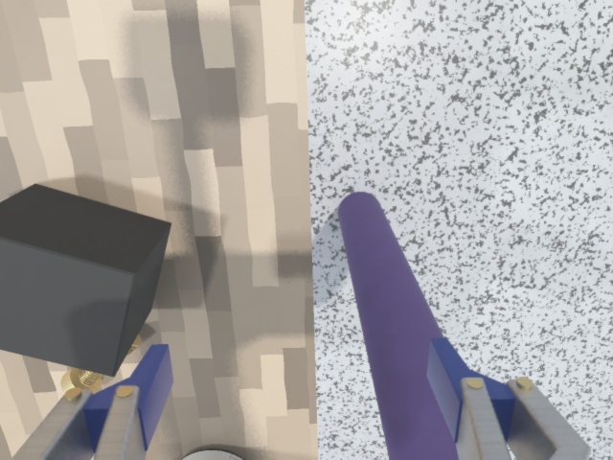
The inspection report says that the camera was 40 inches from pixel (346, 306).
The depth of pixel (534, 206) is 37 inches.
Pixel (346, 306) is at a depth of 40 inches.
